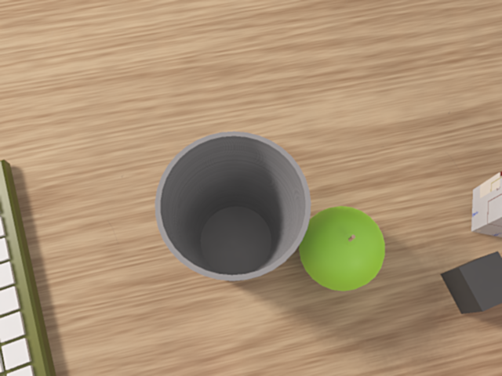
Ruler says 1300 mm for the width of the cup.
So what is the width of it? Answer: Roughly 87 mm. The 1300 mm figure must have the wrong number or unit.
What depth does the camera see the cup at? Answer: Roughly 362 mm from the viewpoint.
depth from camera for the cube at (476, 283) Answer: About 317 mm.
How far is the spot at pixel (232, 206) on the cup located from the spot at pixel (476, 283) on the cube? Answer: It comes to 186 mm.
